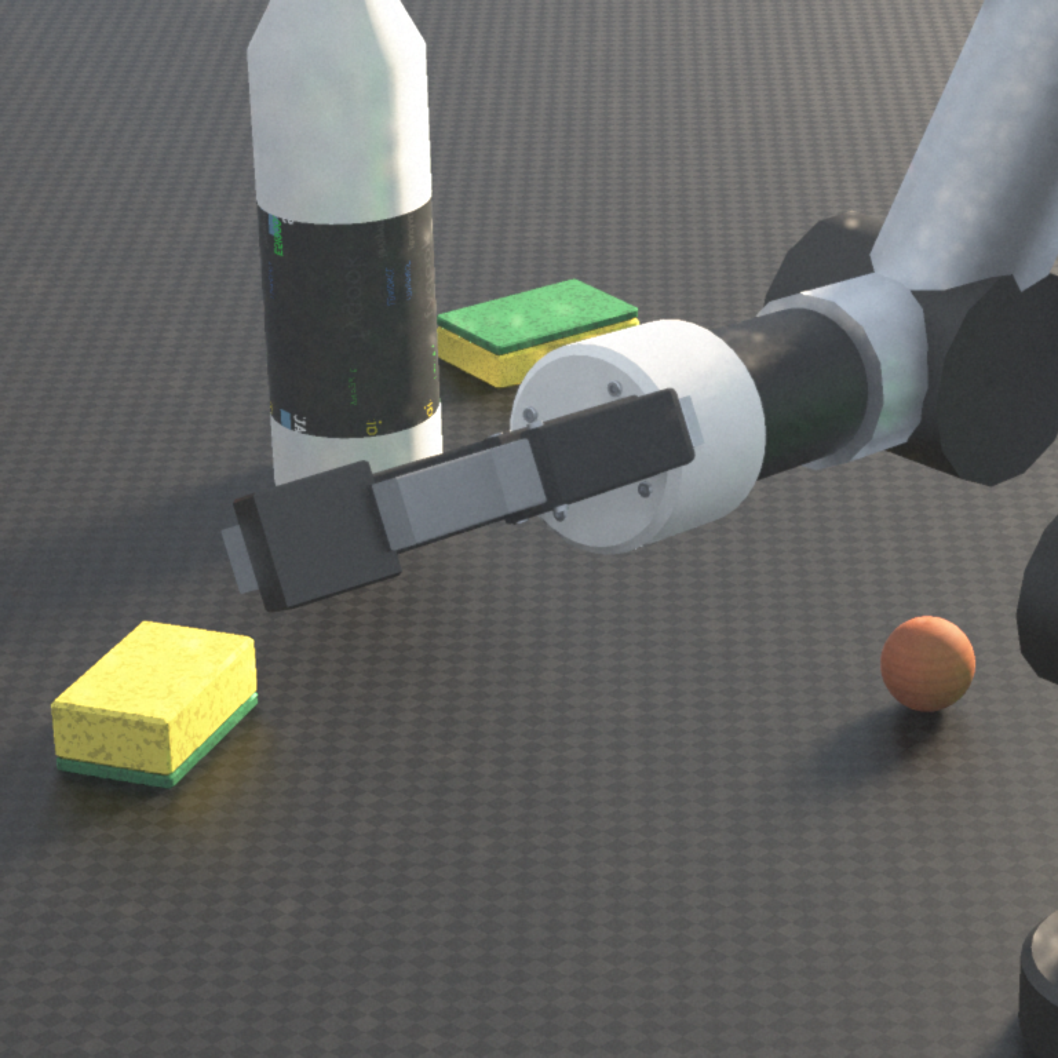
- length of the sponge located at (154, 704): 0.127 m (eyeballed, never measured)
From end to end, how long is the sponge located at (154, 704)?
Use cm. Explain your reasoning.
Depth ≈ 151.9 cm
Edge pixels: (81, 774), (228, 634)
Size in pixels = √((228 − 81)² + (774 − 634)²) = 203 px
Focal length ≈ 3420 px
True size = depth × size in pixels ÷ focal length = 151.9 × 203 ÷ 3420 = 9.0 cm
